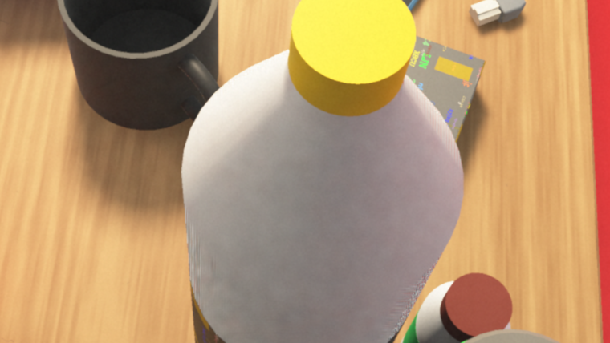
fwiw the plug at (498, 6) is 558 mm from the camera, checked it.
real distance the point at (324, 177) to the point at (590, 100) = 343 mm
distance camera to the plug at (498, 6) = 558 mm
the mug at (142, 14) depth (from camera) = 546 mm
